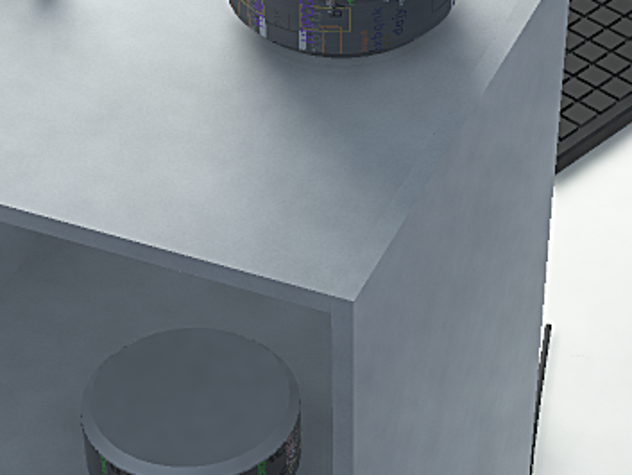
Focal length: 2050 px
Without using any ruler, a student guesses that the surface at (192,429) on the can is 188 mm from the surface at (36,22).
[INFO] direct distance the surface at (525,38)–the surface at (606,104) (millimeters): 590
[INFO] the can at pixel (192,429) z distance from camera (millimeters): 778
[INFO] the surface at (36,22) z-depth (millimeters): 713
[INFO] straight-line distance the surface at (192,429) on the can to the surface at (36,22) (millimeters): 167
